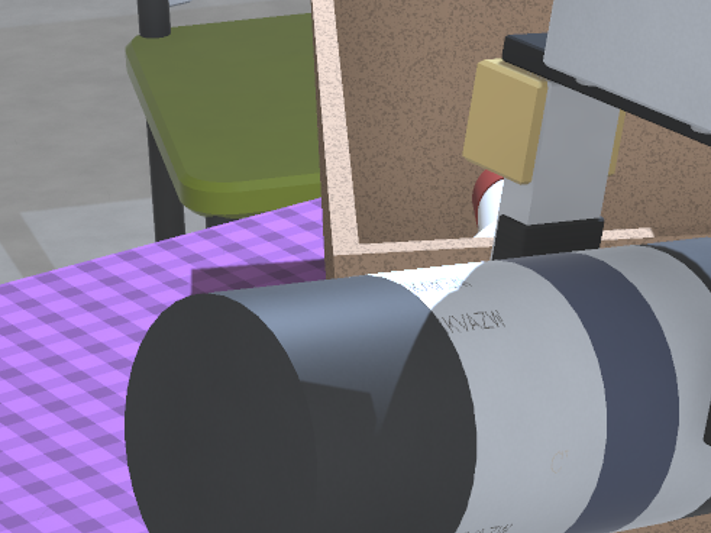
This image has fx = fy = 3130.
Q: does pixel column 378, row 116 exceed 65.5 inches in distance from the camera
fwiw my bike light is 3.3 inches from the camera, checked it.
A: no
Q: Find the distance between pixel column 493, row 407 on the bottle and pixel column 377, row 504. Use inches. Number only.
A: 1.3
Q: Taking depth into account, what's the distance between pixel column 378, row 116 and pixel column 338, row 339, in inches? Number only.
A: 22.3
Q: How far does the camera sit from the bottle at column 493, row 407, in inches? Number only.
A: 23.8
